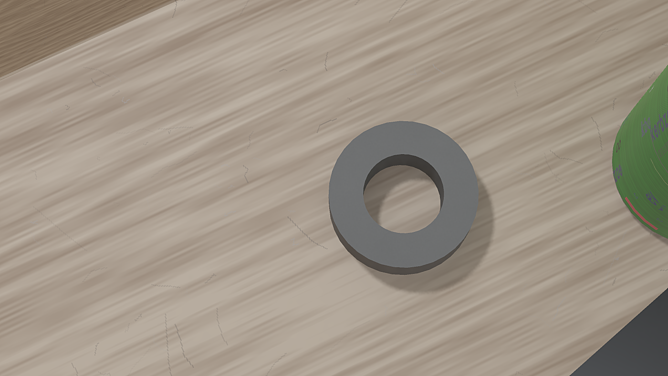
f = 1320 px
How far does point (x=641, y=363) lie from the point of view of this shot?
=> 526mm.
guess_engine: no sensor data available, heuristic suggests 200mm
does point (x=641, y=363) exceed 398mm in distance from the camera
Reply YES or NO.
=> YES.
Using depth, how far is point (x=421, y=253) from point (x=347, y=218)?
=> 32mm.
